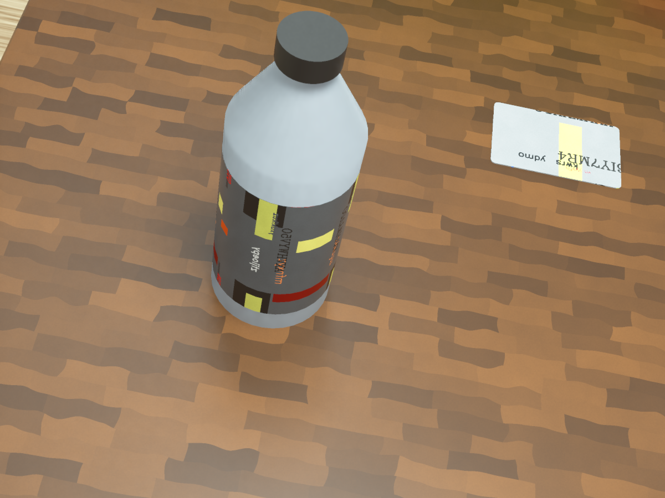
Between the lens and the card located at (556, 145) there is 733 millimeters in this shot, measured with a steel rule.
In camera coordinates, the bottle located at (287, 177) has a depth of 494 millimeters.
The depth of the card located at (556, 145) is 733 millimeters.
